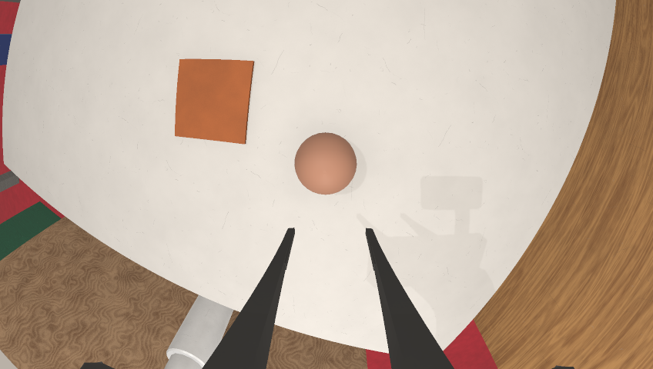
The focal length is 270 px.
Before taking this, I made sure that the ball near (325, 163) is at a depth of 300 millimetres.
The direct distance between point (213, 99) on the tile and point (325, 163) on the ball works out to 189 millimetres.
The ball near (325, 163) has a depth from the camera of 300 millimetres.
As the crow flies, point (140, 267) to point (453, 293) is 997 millimetres.
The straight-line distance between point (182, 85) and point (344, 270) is 385 millimetres.
